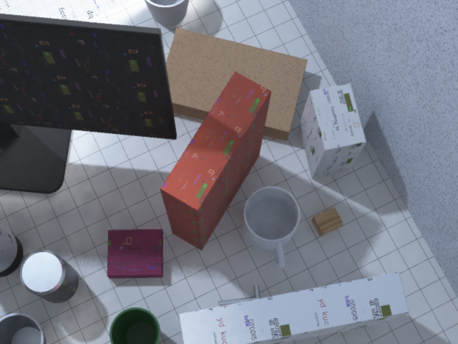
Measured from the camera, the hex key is 47.8 inches away.
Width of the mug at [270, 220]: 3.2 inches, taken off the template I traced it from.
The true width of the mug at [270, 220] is 3.2 inches.
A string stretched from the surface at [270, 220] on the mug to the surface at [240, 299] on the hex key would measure 5.2 inches.
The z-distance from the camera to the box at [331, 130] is 41.6 inches.
